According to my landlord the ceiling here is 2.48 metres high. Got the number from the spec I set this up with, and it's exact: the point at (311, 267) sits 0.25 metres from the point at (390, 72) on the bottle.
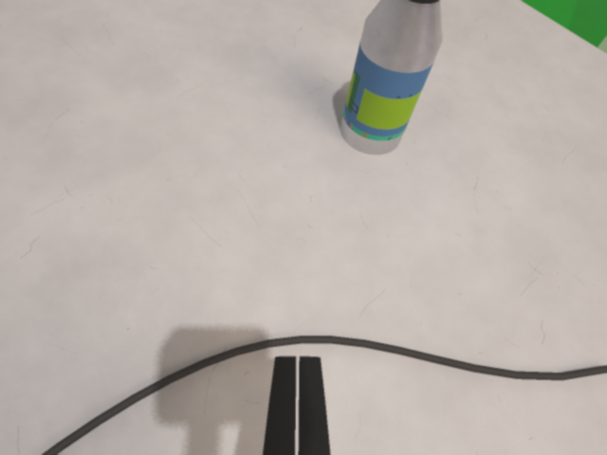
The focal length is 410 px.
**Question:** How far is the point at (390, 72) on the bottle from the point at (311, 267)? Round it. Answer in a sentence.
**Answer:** It's 0.25 metres.

